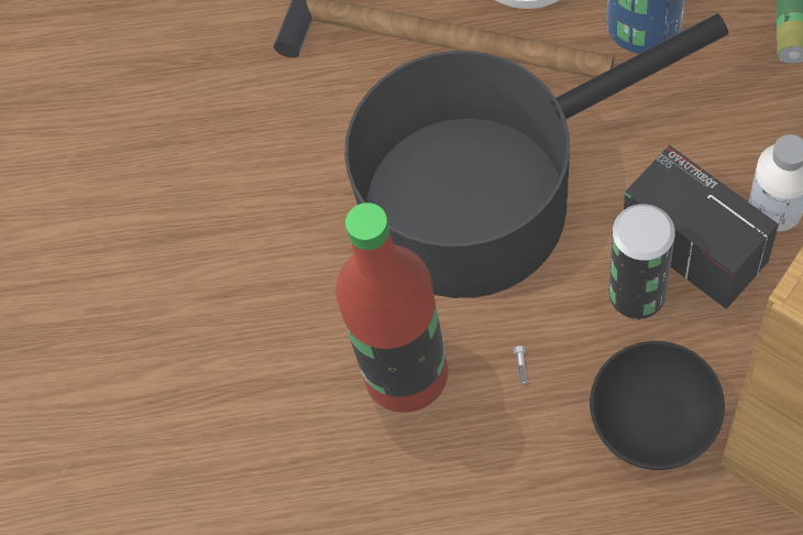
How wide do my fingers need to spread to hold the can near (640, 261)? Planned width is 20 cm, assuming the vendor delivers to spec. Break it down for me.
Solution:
Depth ≈ 128.5 cm
Opposite edges: (611, 257), (670, 265)
Size in the image = √((670 - 611)² + (265 - 257)²) = 60 px
Focal length ≈ 1500 px
Physical size = depth × size in the image / focal length = 128.5 × 60 / 1500 = 5.1 cm
